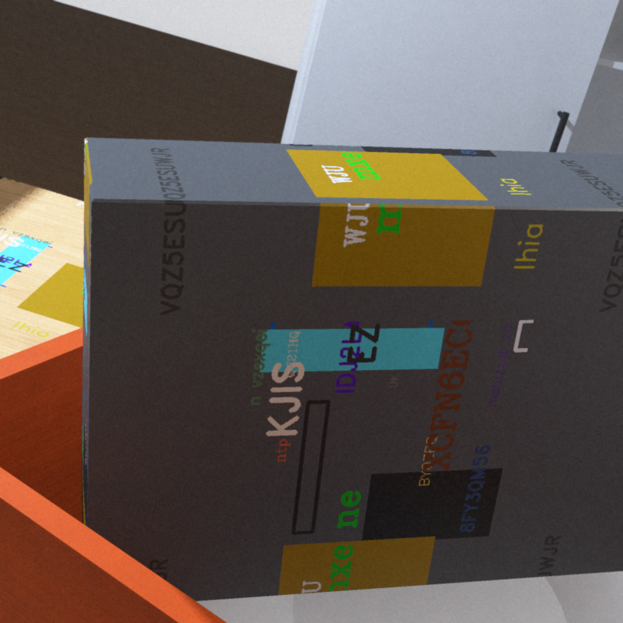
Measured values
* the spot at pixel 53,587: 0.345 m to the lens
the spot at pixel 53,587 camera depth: 0.345 m
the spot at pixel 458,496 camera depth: 0.396 m
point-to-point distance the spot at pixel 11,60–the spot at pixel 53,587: 3.933 m
